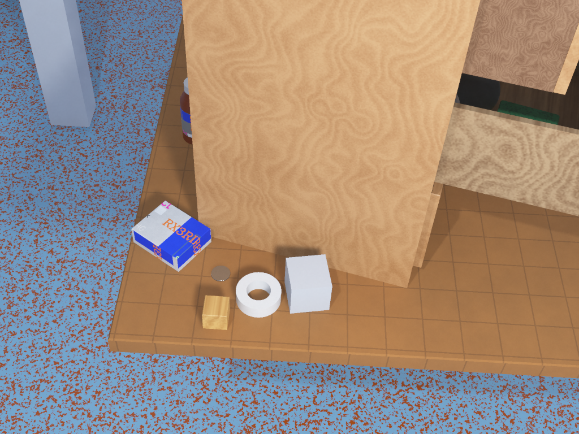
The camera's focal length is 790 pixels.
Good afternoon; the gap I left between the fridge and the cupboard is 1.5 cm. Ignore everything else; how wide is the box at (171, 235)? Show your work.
Depth ≈ 107.6 cm
Opposite edges: (145, 217), (198, 252)
Size in the image = √((198 - 145)² + (252 - 217)²) = 64 px
Actual size = depth · size in the image / focal length = 107.6 · 64 / 790 = 8.7 cm
